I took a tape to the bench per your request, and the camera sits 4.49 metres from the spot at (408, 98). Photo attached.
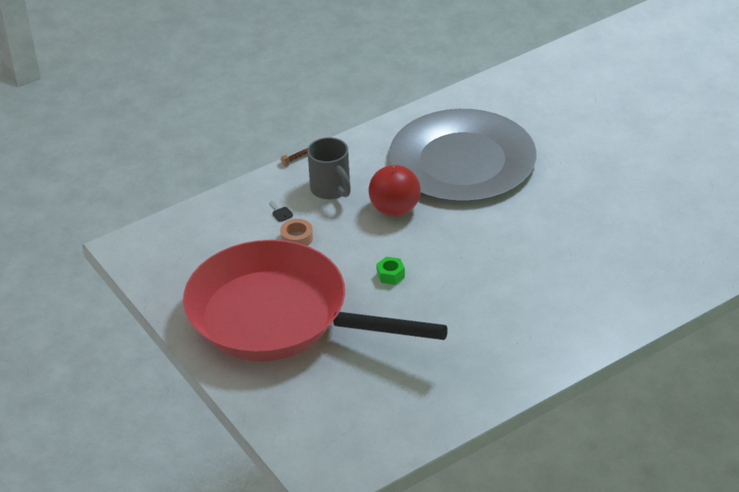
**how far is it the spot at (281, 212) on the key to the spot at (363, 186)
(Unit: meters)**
0.16

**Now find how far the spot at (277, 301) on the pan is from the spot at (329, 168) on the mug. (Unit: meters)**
0.29

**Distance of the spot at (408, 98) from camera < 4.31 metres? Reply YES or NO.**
NO

